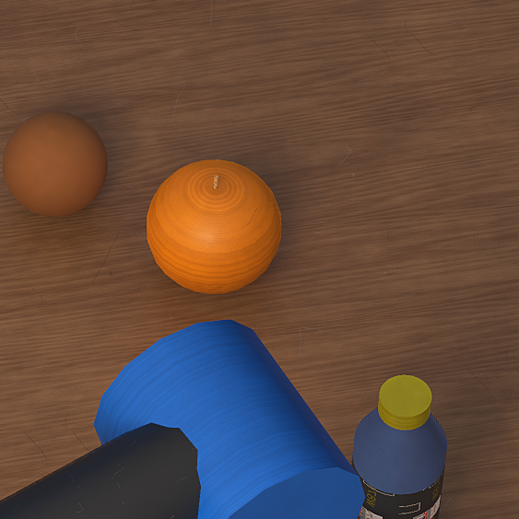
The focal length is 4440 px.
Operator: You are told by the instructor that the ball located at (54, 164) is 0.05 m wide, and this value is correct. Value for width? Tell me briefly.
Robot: 0.05 m
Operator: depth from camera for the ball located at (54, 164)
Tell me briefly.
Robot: Depth: 2.12 m.
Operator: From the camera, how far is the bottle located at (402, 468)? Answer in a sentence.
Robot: The camera is 1.96 m from the bottle located at (402, 468).
